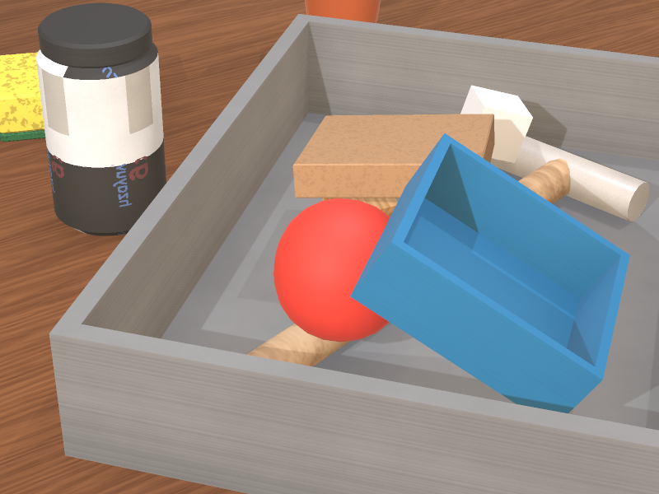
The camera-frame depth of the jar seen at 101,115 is 75.2 cm.
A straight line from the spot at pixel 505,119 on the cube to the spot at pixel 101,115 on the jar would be 25.4 cm long.
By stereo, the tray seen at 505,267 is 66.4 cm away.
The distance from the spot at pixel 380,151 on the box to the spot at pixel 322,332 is 13.2 cm.
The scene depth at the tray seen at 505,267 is 66.4 cm.
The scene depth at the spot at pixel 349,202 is 64.8 cm.
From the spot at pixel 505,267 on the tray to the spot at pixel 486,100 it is 18.7 cm.
